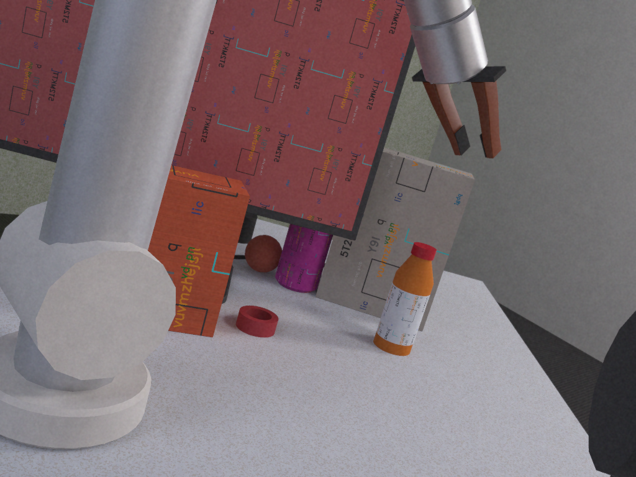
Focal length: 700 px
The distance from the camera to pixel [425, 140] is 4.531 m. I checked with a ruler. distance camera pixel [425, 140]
4.531 m
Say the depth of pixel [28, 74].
roughly 0.858 m
